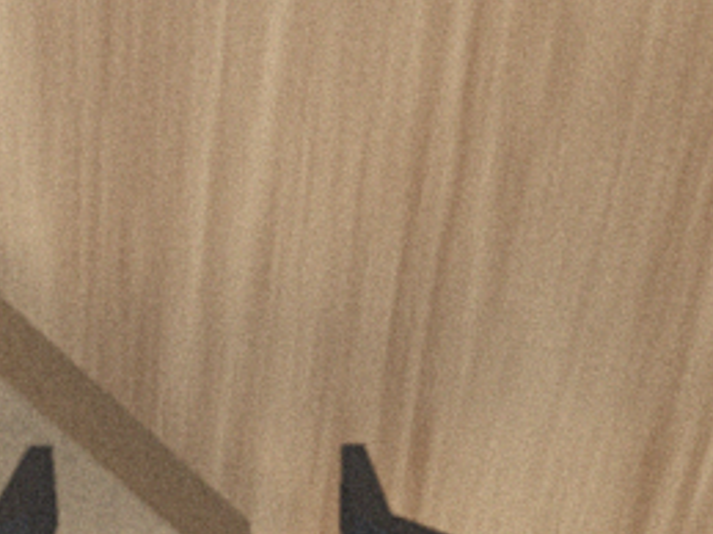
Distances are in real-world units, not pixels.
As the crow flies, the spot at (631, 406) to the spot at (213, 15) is 141 mm.
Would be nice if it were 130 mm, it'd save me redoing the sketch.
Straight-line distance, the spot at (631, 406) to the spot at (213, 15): 141 mm.
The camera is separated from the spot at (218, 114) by 188 mm.
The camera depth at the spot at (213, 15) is 180 mm.
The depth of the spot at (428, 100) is 195 mm.
